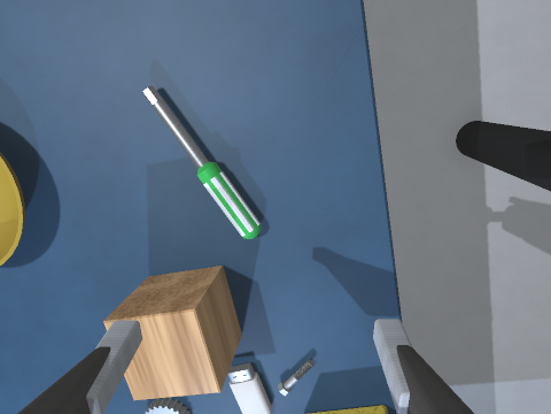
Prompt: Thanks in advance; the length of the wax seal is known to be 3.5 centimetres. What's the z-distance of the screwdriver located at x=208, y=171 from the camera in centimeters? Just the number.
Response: 23.2

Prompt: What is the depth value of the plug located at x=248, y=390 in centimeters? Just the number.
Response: 28.3

